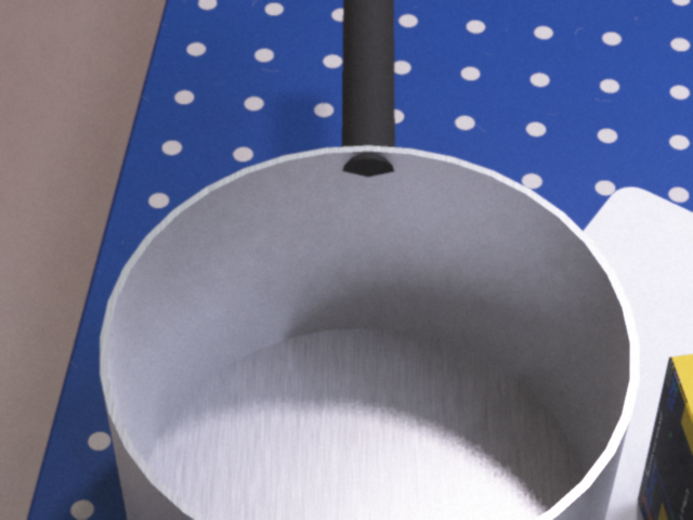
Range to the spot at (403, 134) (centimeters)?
94.7
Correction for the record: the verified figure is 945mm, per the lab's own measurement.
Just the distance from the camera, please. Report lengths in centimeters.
94.5
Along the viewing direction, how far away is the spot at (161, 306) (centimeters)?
77.7
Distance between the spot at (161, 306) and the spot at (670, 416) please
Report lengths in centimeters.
20.6
